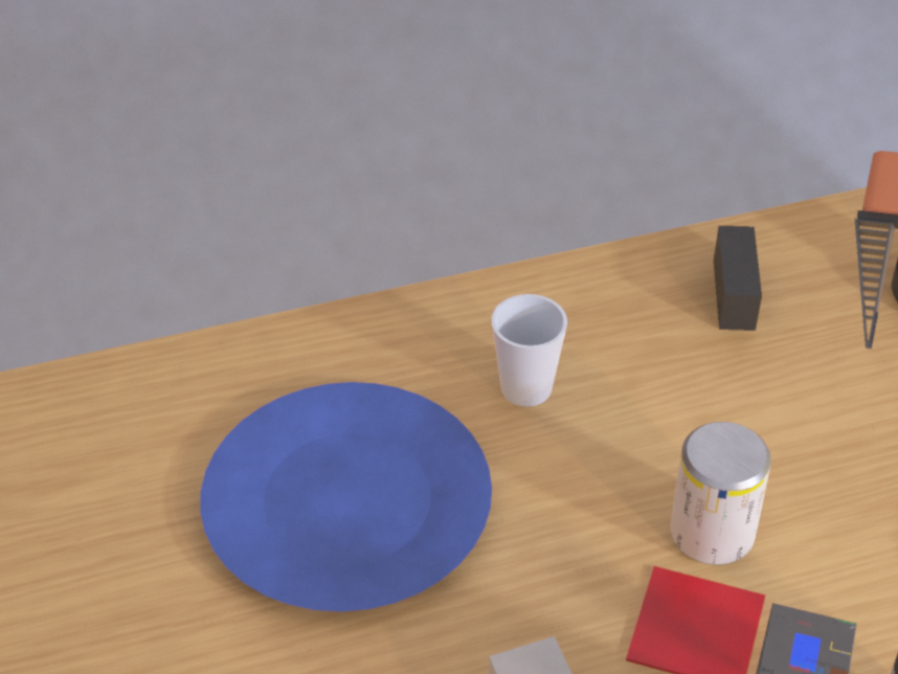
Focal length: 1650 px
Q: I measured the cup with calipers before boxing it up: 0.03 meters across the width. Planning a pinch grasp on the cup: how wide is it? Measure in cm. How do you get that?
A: True size ~ 3.0 cm (as stated)
Answer: 3.0 cm
